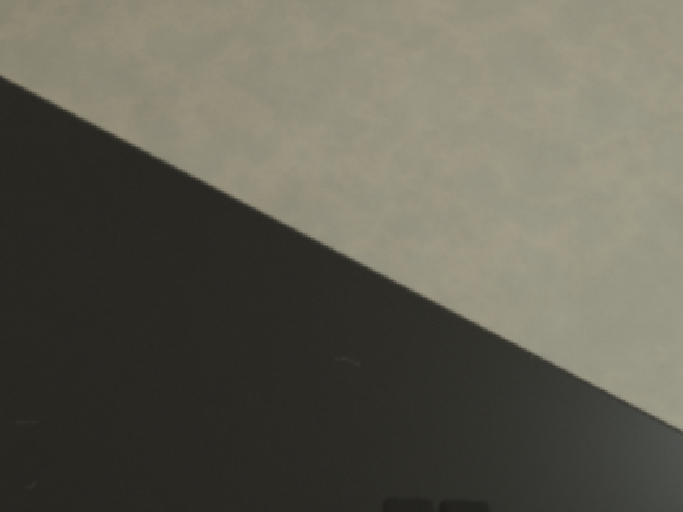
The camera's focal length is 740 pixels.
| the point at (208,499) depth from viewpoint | 20.9cm. |
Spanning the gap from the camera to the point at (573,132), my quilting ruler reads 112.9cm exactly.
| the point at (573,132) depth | 112.9cm. |
